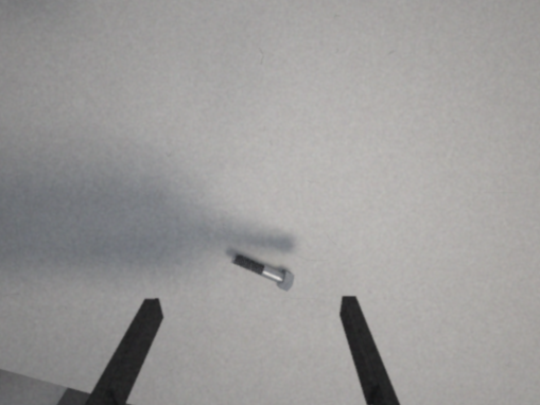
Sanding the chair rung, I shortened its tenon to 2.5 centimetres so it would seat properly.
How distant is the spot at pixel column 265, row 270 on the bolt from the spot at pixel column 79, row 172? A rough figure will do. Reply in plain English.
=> It comes to 13 centimetres.
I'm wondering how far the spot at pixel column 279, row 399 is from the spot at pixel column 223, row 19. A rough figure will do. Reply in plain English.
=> ~32 centimetres
